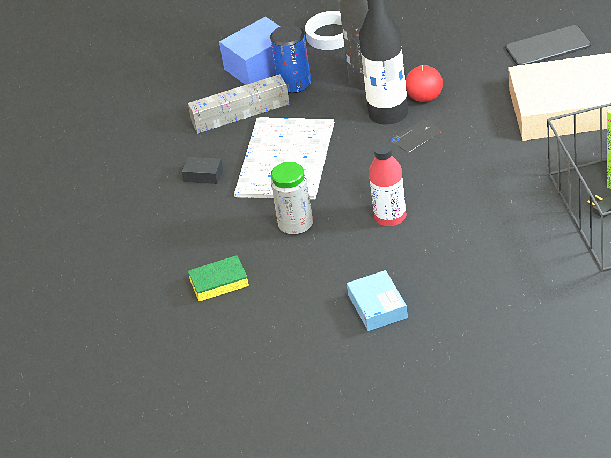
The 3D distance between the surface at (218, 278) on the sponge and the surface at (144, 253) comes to 0.18 m.
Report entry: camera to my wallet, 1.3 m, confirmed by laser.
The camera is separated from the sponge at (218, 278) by 3.03 m.
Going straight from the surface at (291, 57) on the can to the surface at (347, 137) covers 0.2 m.
